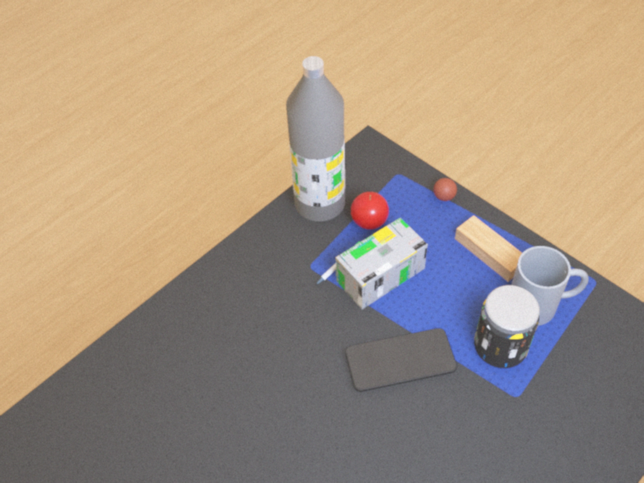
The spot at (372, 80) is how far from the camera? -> ~109 in.
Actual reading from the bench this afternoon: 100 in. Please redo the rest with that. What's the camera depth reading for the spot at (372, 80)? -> 100 in.
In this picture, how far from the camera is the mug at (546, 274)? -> ~44.1 in.
